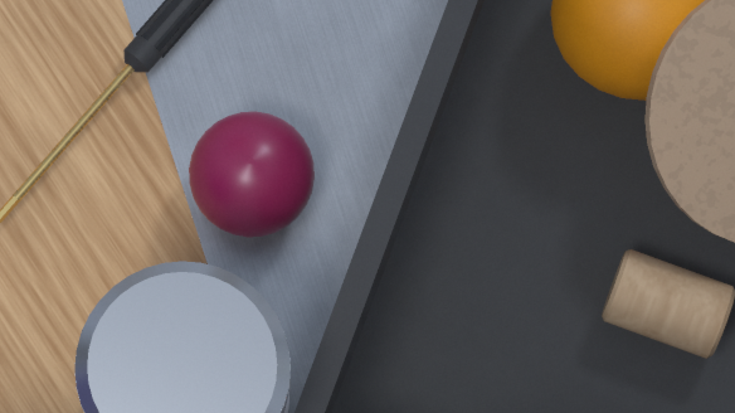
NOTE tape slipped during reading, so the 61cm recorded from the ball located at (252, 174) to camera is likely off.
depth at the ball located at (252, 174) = 109cm
